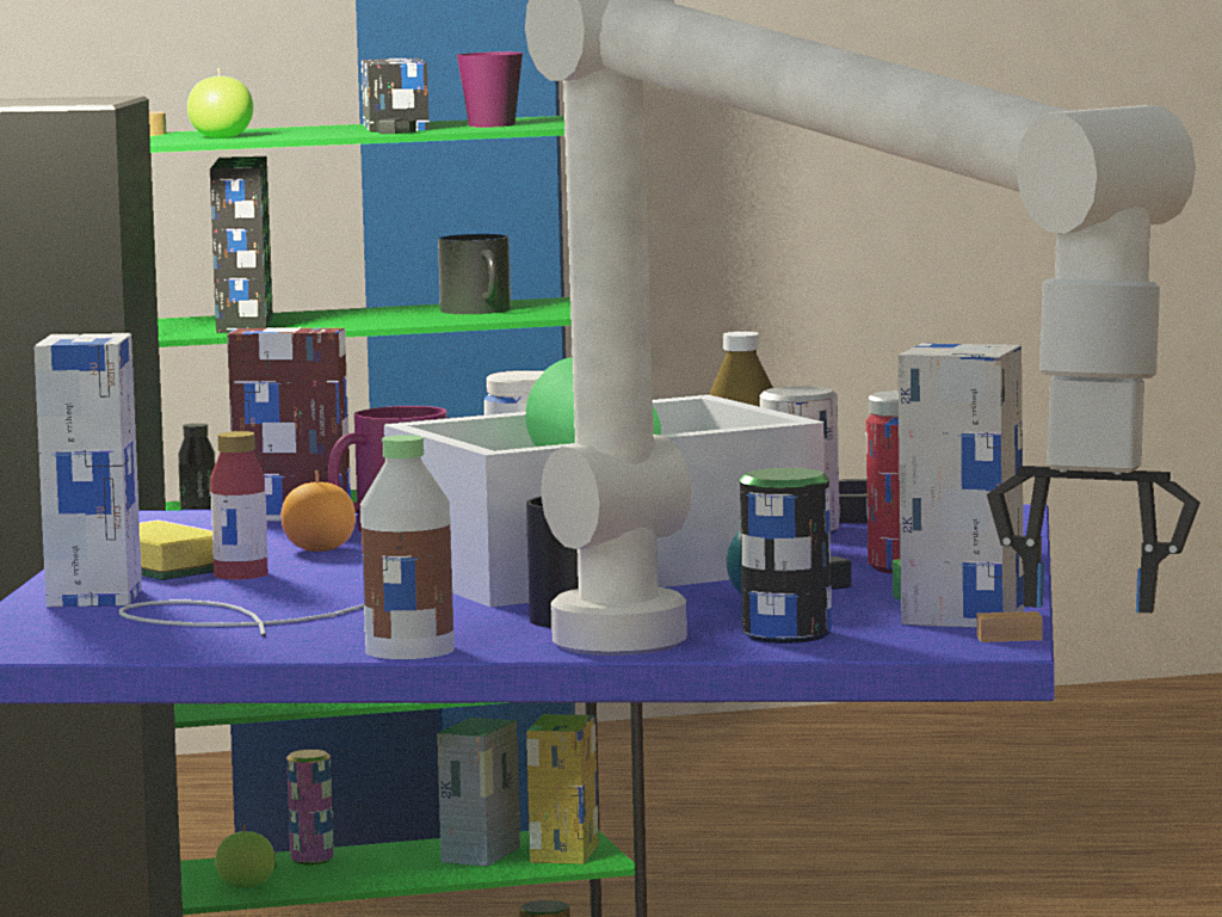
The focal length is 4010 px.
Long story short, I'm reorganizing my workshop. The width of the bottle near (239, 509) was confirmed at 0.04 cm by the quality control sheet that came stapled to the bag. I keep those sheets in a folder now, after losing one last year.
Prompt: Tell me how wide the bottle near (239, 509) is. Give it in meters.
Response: About 0.04 meters, going by the photo. Is 0.04 cm a typo?

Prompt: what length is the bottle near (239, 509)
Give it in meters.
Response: Around 0.12 meters

